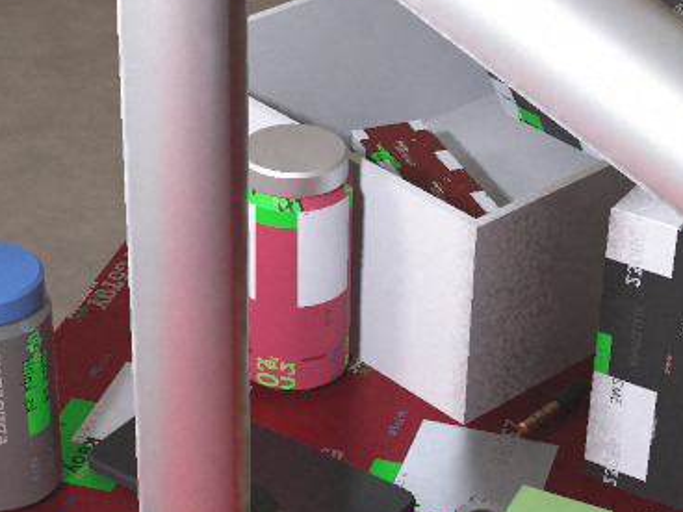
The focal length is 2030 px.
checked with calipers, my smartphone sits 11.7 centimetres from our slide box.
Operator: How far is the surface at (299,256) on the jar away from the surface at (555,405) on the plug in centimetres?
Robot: 15.8 cm
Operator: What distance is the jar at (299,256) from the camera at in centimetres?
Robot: 103.4 cm
